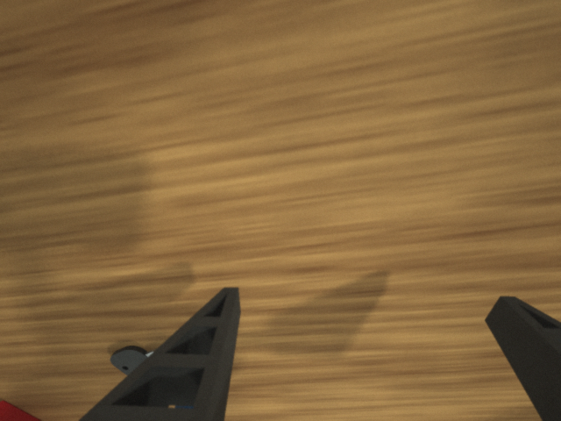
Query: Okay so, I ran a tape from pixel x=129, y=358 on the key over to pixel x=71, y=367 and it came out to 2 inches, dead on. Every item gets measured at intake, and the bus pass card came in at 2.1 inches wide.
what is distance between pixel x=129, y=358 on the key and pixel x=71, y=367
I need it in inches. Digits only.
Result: 2
